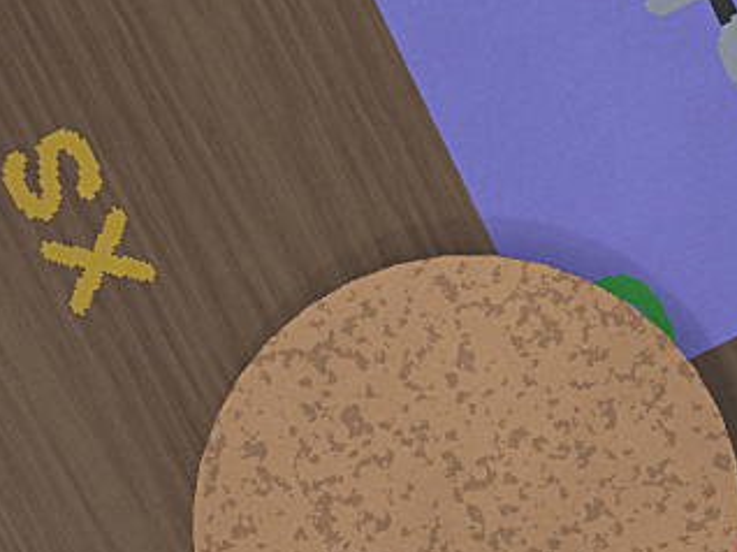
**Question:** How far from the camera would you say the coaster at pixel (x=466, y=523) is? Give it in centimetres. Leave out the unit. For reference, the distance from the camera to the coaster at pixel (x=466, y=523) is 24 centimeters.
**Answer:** 24

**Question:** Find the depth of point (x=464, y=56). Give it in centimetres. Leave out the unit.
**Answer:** 23.7

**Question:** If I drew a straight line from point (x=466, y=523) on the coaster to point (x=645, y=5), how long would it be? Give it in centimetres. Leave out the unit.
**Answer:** 10.9

